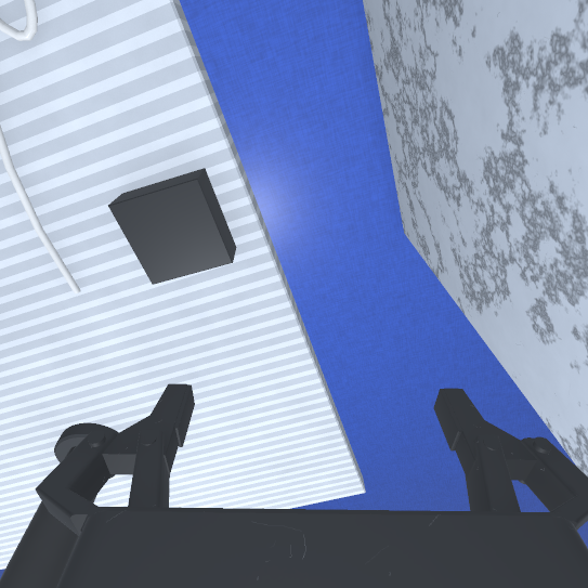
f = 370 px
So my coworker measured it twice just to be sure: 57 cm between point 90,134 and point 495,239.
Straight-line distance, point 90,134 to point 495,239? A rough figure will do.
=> 57 cm
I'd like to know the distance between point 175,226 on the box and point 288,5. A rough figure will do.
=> about 94 cm
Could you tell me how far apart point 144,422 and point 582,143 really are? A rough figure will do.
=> about 43 cm
